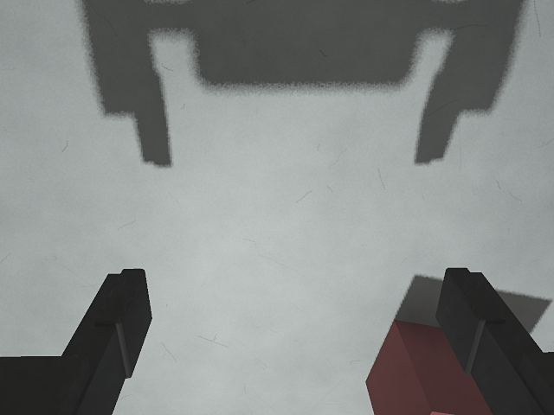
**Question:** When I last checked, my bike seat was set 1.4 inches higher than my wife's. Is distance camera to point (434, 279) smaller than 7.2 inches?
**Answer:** no

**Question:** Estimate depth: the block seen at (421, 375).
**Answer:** 8.1 inches

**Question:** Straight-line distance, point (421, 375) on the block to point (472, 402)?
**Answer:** 1 inch

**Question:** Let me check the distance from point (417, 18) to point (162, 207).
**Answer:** 5.5 inches

